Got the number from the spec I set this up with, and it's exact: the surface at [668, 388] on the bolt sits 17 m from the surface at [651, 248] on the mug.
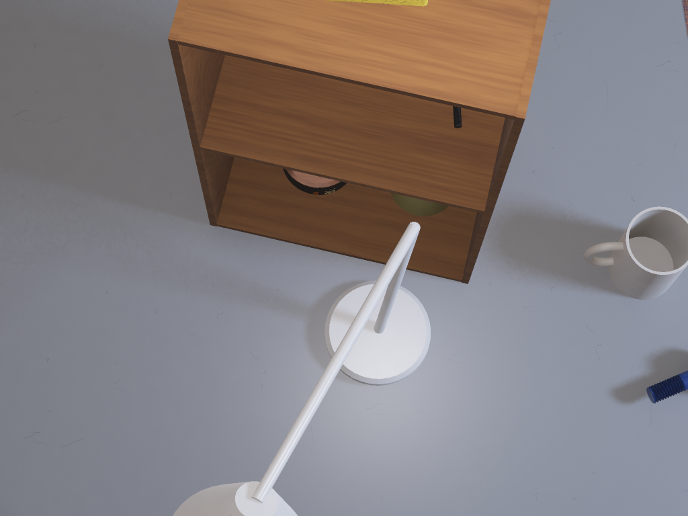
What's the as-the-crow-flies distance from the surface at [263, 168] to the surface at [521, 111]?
~59cm.
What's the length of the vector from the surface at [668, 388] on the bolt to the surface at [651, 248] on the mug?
About 17cm, going by the photo. Is 17 m a typo?
